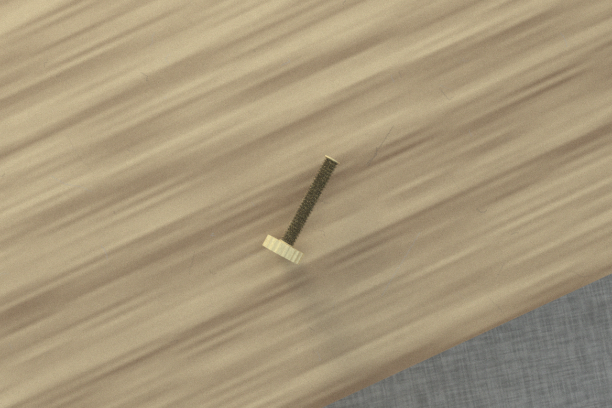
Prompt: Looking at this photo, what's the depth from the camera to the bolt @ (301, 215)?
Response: ~49.7 centimeters

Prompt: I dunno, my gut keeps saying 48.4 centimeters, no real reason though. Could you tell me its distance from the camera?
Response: ~49.7 centimeters

